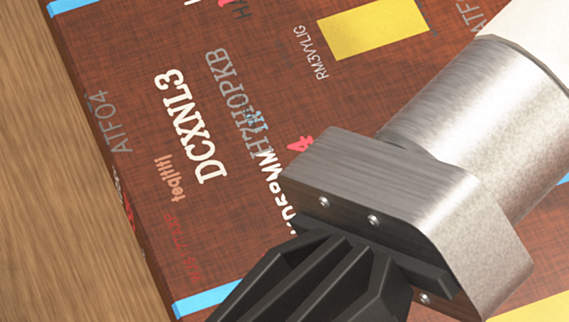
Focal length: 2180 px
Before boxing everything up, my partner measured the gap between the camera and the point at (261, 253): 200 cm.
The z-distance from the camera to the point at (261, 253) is 200 cm.
